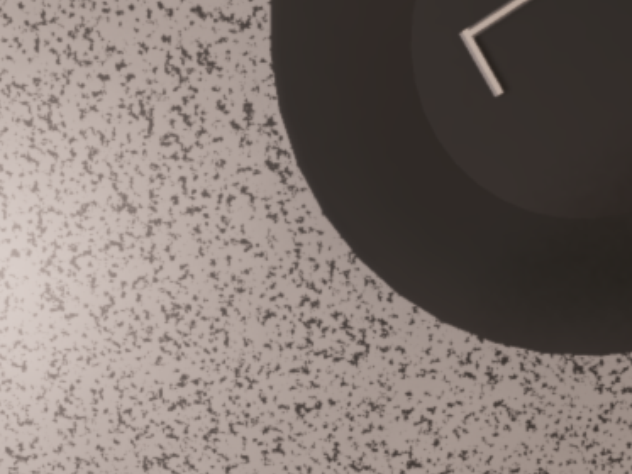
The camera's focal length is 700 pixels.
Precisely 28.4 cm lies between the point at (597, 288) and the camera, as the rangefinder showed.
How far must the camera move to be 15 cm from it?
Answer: 13.4 cm
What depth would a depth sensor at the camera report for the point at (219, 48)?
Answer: 29.5 cm
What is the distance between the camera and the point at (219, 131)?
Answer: 30 cm
